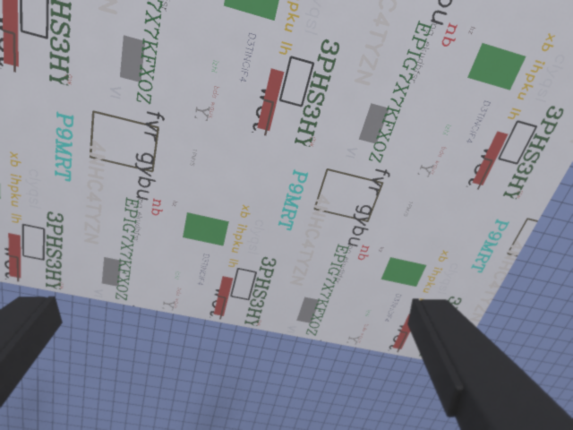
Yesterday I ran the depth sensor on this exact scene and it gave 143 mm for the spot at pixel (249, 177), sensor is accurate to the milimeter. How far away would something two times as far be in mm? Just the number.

286

